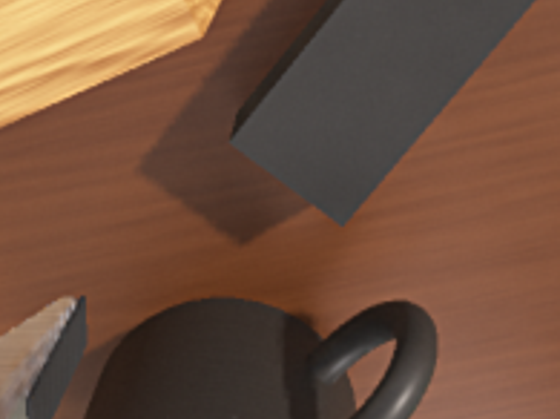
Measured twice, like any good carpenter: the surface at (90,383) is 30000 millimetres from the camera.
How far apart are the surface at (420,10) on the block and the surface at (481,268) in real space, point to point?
84 millimetres.
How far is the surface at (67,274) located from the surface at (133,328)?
24 millimetres.
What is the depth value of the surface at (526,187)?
297 millimetres.
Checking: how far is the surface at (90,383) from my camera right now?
That 30000 millimetres doesn't fit this picture. I'd estimate 322 millimetres.
